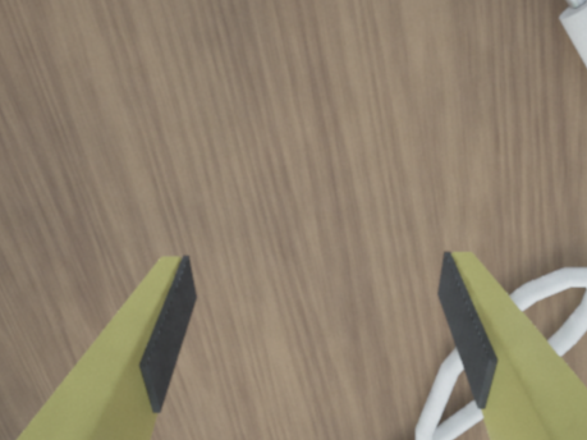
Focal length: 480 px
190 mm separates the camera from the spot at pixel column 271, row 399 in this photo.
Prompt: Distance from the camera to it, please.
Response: 190 mm

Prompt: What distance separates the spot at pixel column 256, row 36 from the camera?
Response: 147 mm

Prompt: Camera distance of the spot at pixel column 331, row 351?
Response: 183 mm

